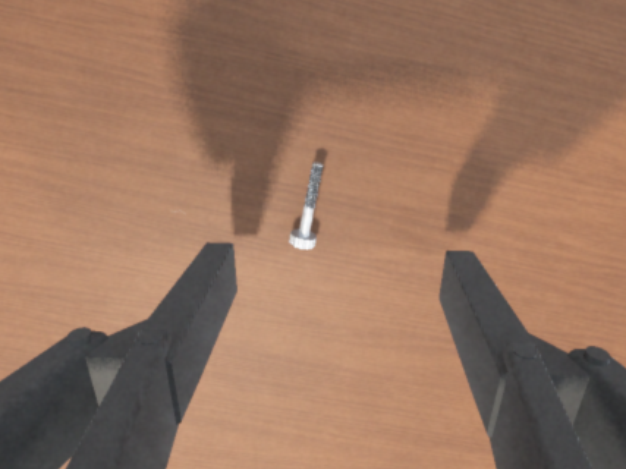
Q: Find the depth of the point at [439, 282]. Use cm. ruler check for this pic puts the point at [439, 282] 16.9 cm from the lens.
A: 16.9
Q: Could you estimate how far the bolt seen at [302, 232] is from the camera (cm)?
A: 15.4
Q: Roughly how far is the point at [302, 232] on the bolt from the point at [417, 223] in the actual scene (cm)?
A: 4.2
